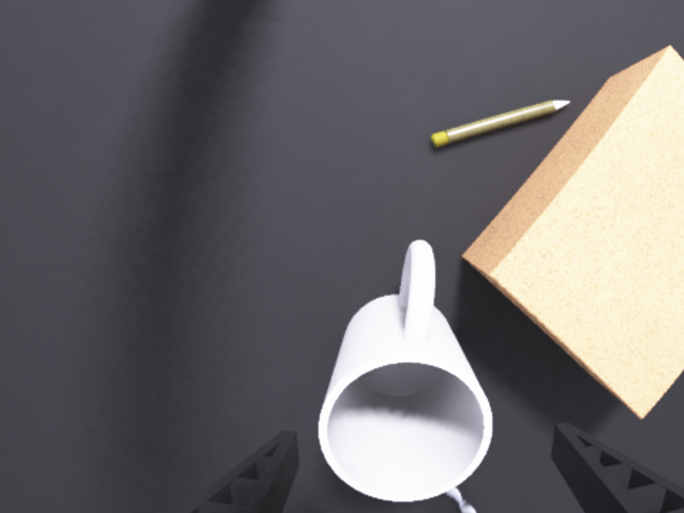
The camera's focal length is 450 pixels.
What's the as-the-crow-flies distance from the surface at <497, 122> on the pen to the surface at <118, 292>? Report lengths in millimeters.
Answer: Roughly 261 mm.
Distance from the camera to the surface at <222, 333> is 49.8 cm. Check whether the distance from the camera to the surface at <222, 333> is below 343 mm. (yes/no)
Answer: no
